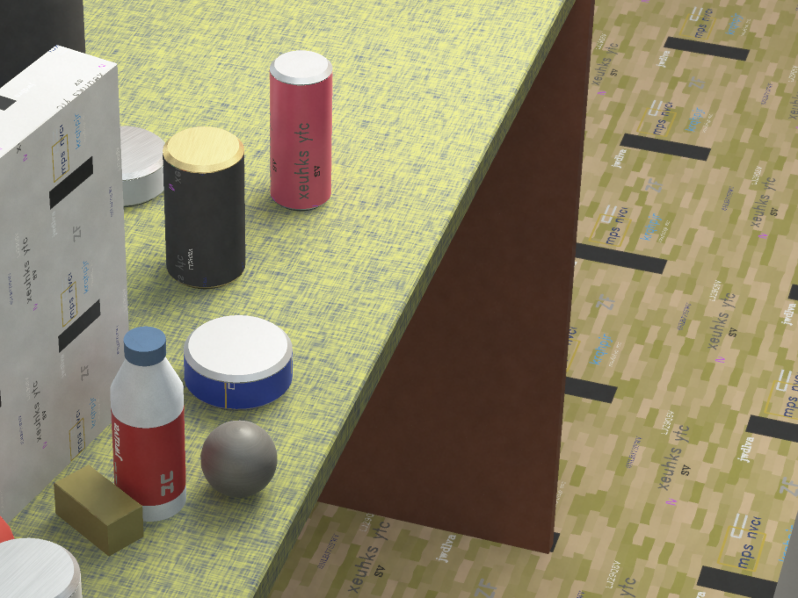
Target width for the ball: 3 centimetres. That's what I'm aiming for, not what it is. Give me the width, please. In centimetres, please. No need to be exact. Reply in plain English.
Edge to edge, the ball spans 6 centimetres.

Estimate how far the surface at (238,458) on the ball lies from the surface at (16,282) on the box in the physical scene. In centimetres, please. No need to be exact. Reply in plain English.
A straight line from the surface at (16,282) on the box to the surface at (238,458) on the ball would be 22 centimetres long.

